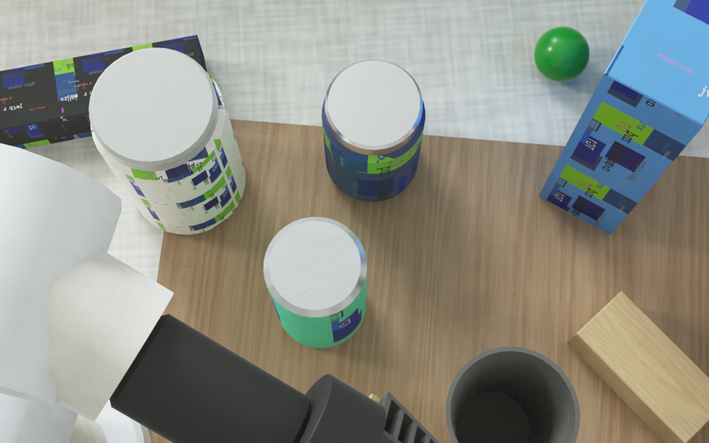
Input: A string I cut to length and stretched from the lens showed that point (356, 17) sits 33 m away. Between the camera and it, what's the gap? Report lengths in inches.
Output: About 33 inches, going by the photo. Is 33 m a typo?
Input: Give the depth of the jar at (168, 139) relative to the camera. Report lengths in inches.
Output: About 25 inches.
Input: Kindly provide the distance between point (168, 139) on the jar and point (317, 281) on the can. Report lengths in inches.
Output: About 5 inches.
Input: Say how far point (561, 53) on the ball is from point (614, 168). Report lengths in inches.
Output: About 6 inches.
